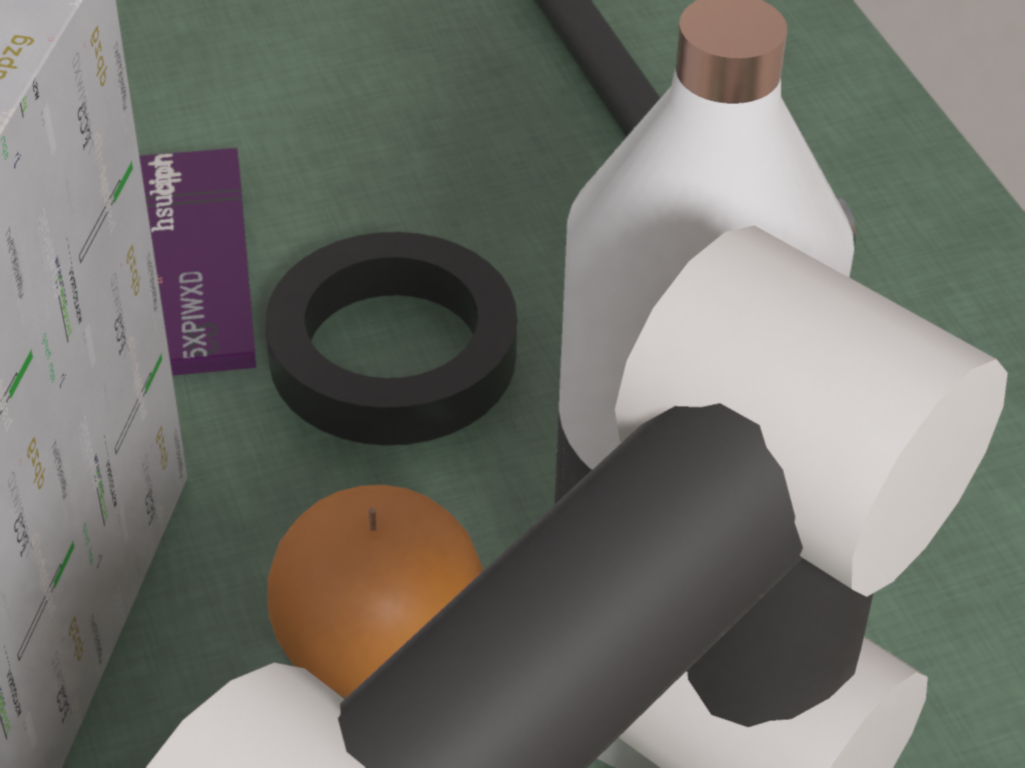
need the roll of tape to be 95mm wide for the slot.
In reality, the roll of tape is 108mm wide.
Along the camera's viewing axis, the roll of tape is 869mm out.
